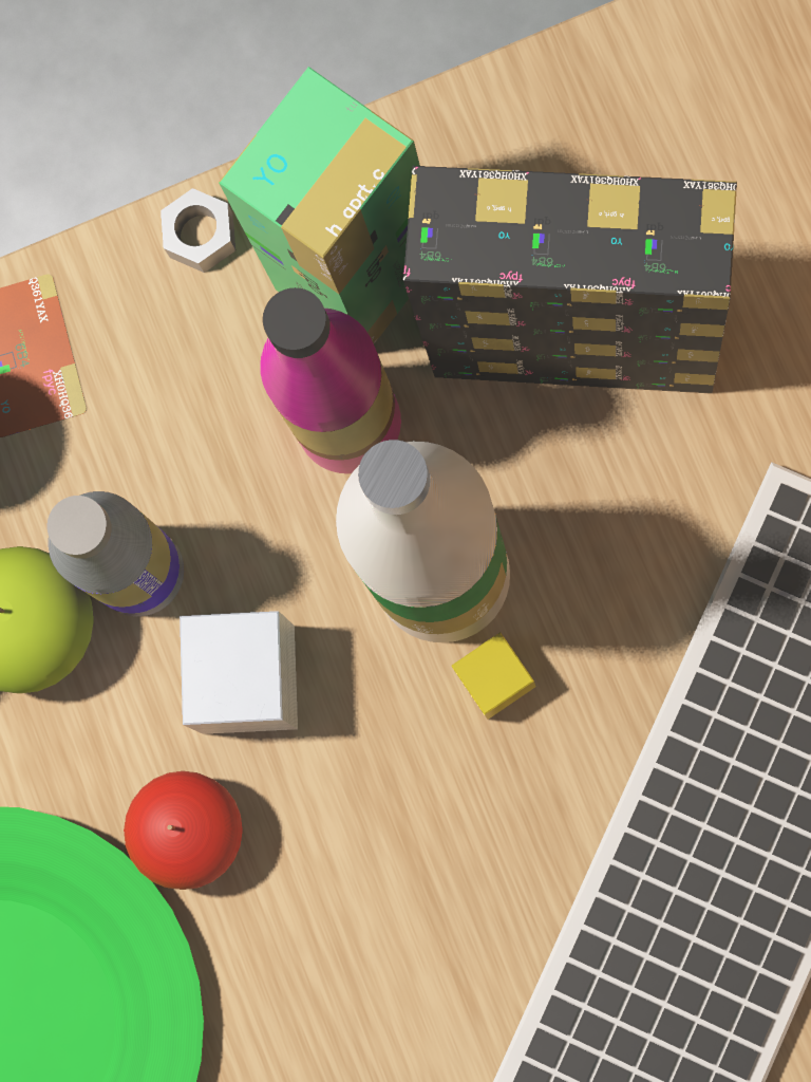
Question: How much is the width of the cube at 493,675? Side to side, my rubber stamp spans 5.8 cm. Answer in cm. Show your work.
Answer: Distance ≈ 126.4 cm
Edges: (469, 692), (518, 659)
Size in the image = sqrt((518 - 469)^2 + (692 - 659)^2) = 59 px
Focal length ≈ 2340 px
True size = distance * size in the image / focal length = 126.4 * 59 / 2340 = 3.2 cm
